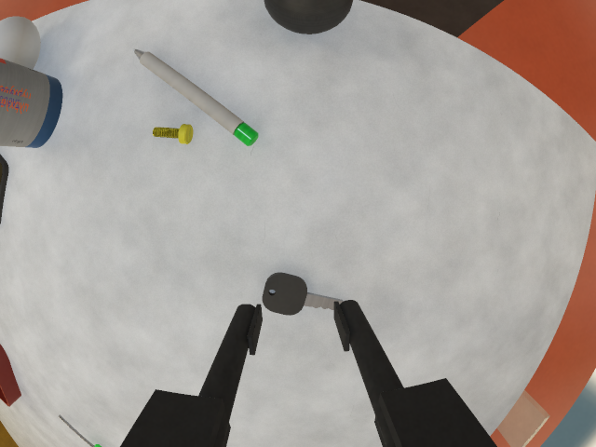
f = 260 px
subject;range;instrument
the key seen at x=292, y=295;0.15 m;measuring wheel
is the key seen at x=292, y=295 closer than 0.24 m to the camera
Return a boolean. true
